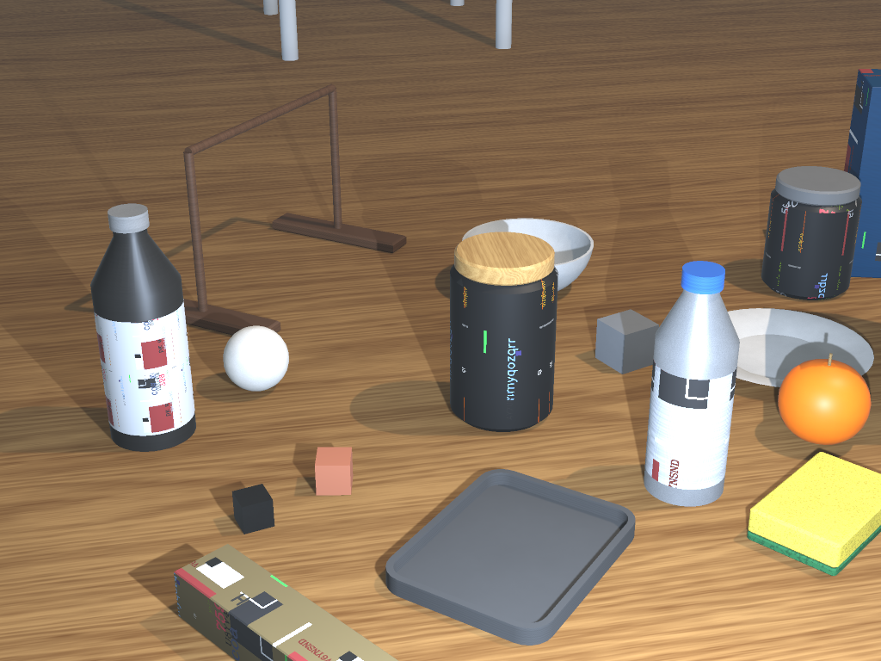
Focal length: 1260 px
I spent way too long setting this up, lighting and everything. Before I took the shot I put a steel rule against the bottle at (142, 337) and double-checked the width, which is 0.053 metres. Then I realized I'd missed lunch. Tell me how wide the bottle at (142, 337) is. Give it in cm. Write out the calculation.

True size = 5.3 cm (from the question)
No estimate is needed, so the answer is 5.3 cm.
